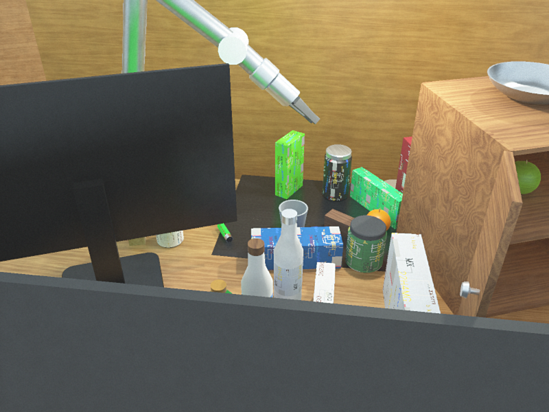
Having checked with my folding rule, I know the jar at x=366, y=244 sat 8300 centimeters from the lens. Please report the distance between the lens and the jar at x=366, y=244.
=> It looks closer to 114.9 centimeters, so I'd double-check that 8300 centimeters.
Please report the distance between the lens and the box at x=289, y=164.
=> 140.2 centimeters.
